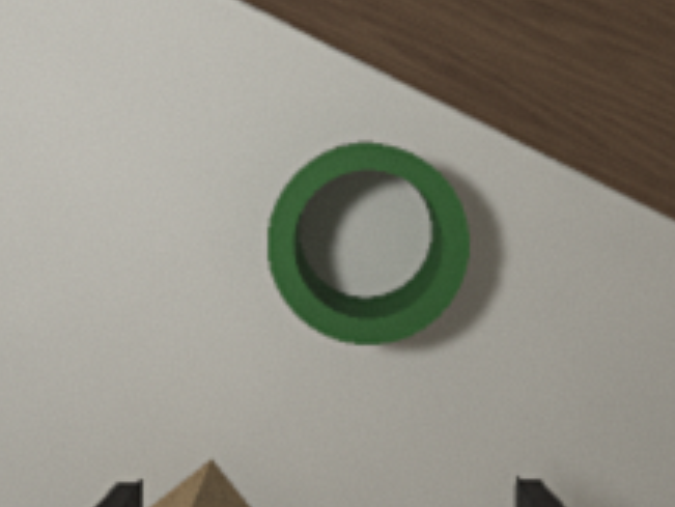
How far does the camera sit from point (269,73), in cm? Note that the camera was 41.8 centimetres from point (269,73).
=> 41.8 centimetres
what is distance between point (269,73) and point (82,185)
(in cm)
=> Approximately 13.9 centimetres
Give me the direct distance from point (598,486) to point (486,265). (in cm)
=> Approximately 15.9 centimetres
